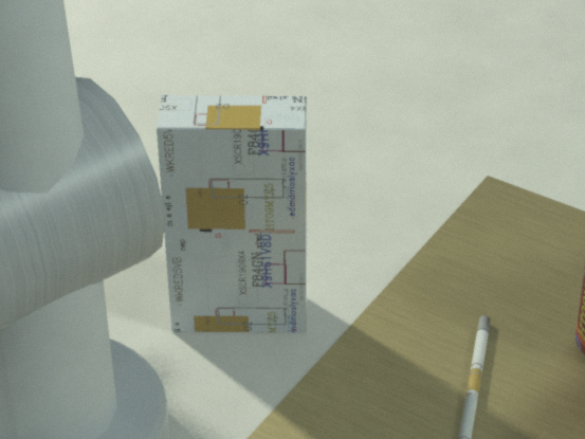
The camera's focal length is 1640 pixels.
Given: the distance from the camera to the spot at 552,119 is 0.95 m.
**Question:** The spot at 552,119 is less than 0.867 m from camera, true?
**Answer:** No.

